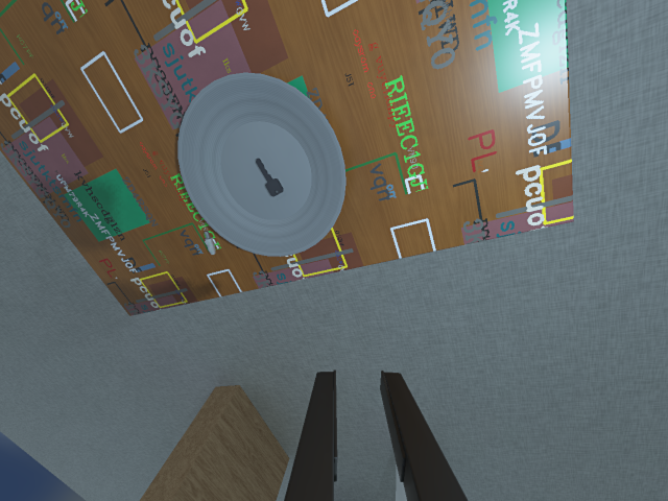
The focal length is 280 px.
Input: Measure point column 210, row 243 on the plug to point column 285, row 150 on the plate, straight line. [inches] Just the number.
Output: 6.9
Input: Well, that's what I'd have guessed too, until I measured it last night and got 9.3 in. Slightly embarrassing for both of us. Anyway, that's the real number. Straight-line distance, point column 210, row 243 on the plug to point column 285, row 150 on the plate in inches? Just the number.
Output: 9.3
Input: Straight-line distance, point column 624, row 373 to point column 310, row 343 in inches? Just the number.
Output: 65.6
